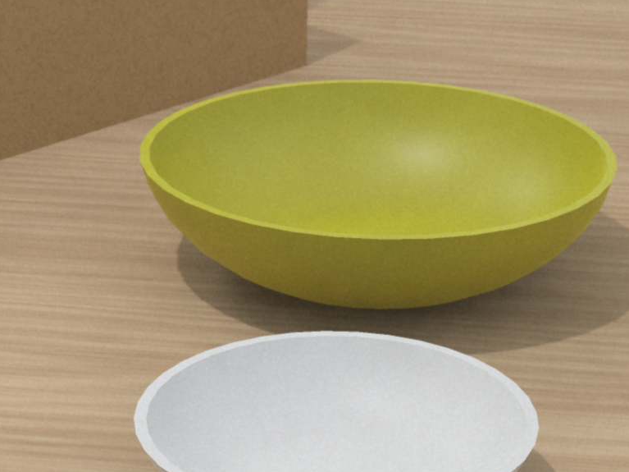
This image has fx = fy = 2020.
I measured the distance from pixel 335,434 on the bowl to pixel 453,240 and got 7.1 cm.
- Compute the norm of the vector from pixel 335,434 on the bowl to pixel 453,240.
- 7.1 cm
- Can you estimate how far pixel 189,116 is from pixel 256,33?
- approx. 16.1 cm
